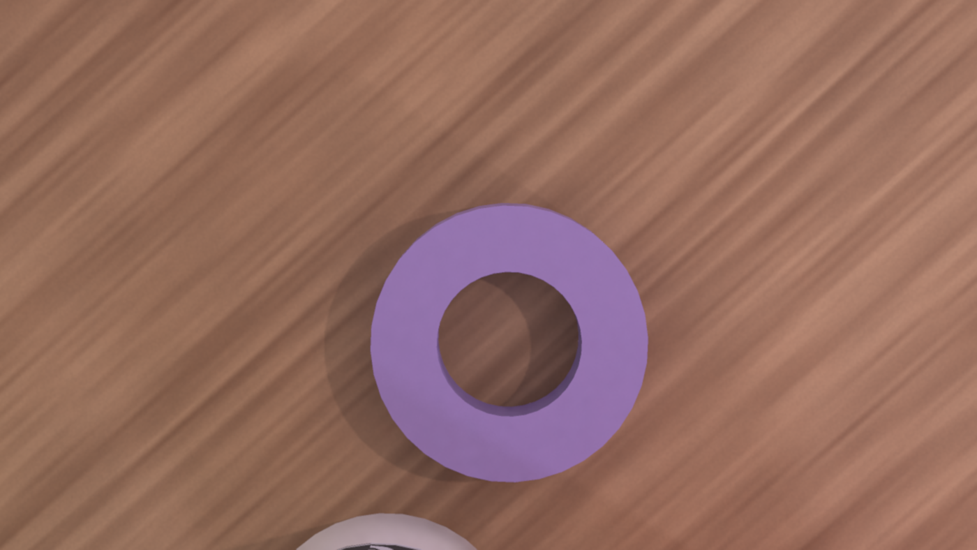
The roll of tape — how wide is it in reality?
Approximately 2.4 inches.
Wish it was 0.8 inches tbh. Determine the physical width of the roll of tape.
About 2.4 inches.
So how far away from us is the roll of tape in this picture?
21 inches, roughly.
